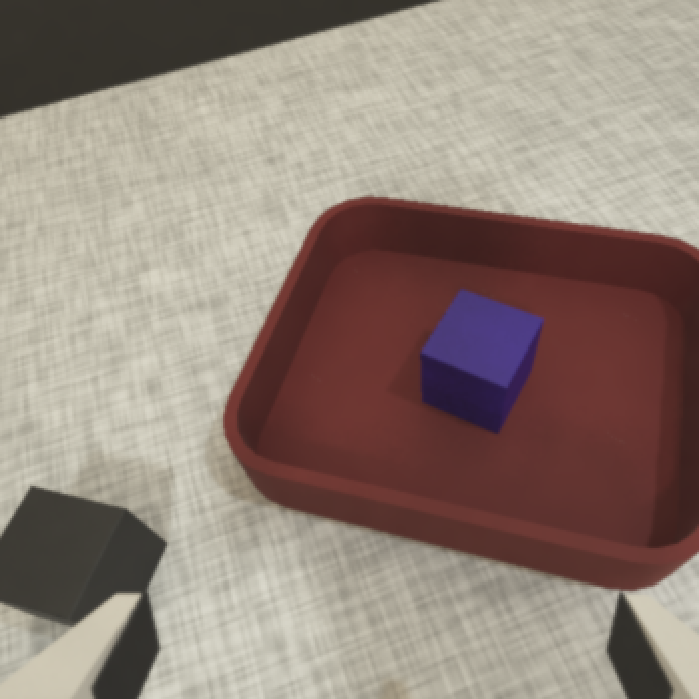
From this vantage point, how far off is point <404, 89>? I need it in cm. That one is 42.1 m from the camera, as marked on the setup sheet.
42.1 m can't be right. It looks like about 42.1 cm.
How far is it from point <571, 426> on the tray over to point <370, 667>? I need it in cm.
13 cm.
